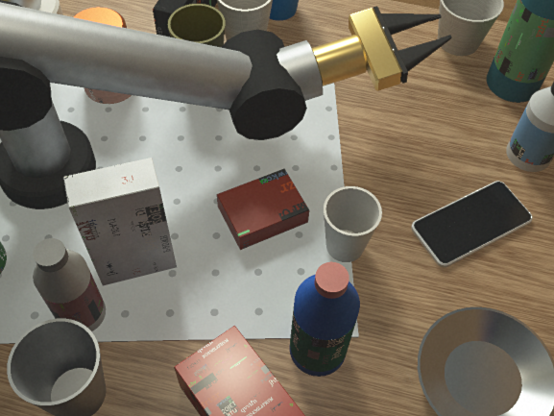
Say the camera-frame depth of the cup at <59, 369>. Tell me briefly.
Looks like 71.8 cm.
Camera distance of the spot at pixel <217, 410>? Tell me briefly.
I'd say 65.1 cm.
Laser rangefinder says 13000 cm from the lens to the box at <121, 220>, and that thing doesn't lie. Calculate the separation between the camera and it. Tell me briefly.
That 13000 cm doesn't fit this picture. I'd estimate 68.8 cm.
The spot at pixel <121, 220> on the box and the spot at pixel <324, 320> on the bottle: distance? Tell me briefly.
That's roughly 22.8 cm.
